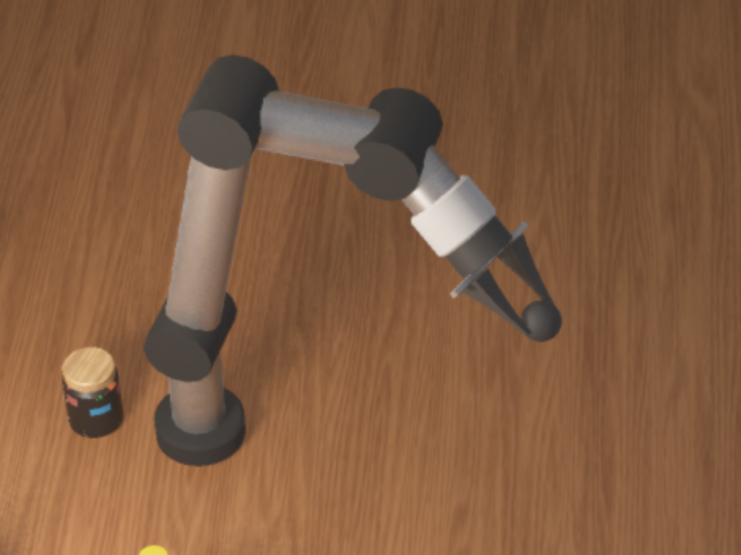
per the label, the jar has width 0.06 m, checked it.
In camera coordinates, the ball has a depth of 2.68 m.
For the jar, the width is 0.06 m.
